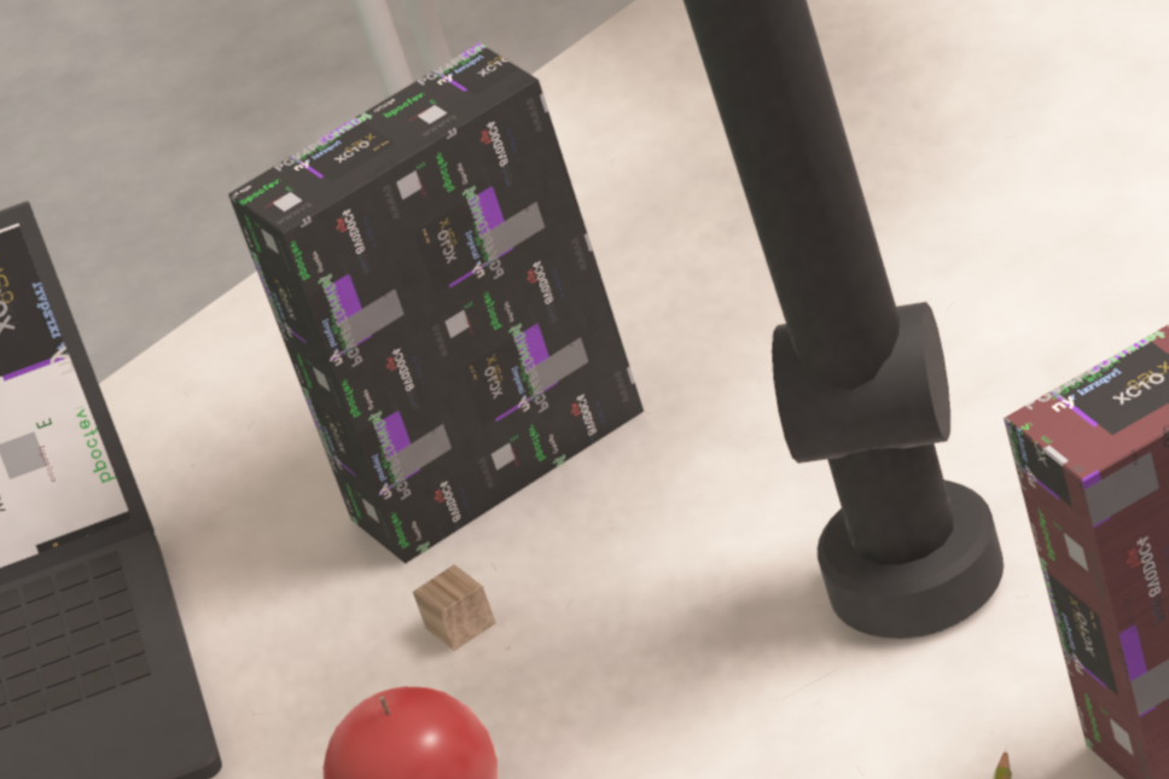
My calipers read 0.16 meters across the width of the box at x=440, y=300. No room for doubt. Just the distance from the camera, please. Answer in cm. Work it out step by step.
Actual span = 16.0 cm (your figure)
Endpoints: (291, 360), (591, 247)
Span in the image = √((591 - 291)² + (360 - 247)²) = 321 px
Focal length ≈ 4300 px
Distance = focal length × actual span / span in the image = 4300 × 16.0 / 321 = 214.3 cm
